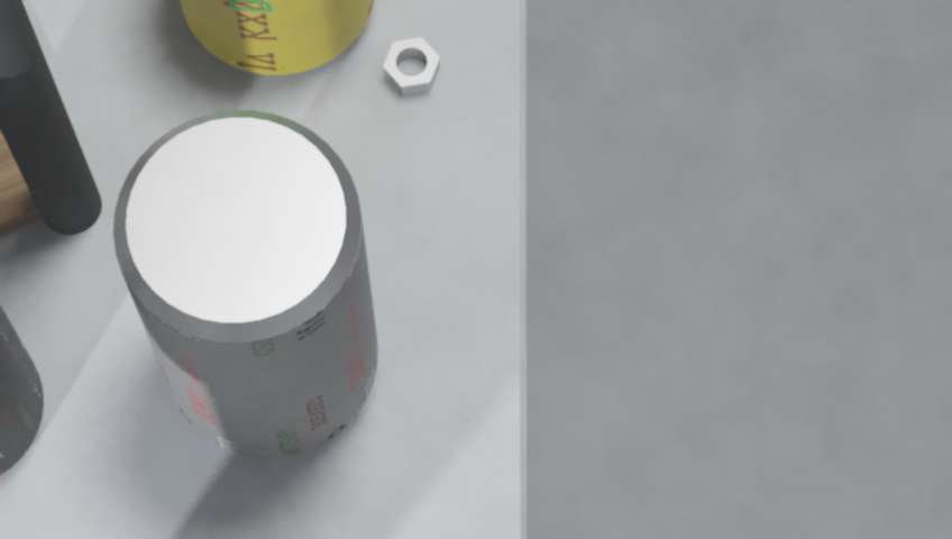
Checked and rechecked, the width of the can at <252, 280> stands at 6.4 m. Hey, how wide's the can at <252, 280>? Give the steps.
6.4 m can't be right, so I'll go by the picture.
Distance ~ 64.5 cm
Edge pixels: (133, 300), (367, 267)
Size in the image = sqrt((367 - 133)**2 + (300 - 267)**2) = 236 px
Focal length ~ 2420 px
True size = distance * size in the image / focal length = 64.5 * 236 / 2420 = 6.3 cm
